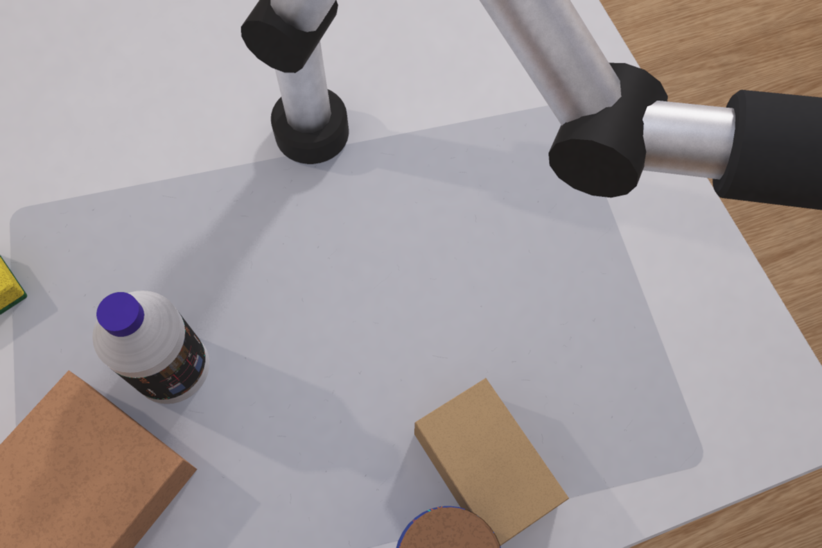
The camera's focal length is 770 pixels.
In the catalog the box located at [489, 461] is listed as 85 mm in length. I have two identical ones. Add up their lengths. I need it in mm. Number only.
170

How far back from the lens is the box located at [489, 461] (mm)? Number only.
453

